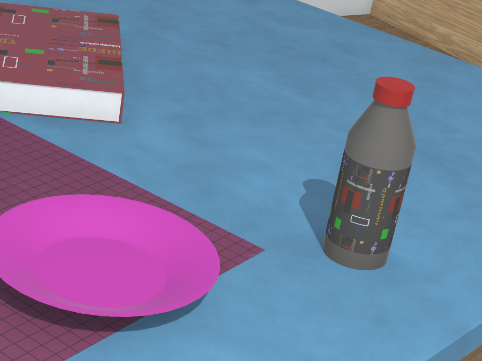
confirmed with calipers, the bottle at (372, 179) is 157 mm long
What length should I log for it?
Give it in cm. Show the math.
Real size = 15.7 cm (your figure)
There's nothing to calculate: the length is 15.7 cm.
